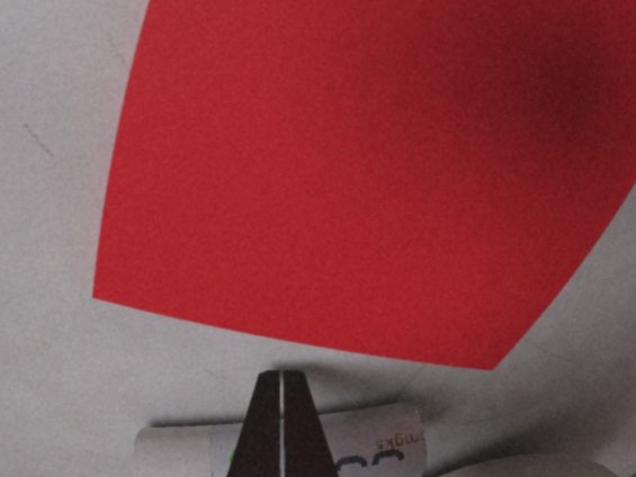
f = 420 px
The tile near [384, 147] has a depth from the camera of 59 mm.
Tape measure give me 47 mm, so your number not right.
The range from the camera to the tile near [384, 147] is 47 mm.
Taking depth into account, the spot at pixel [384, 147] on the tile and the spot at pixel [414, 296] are 25 mm apart.
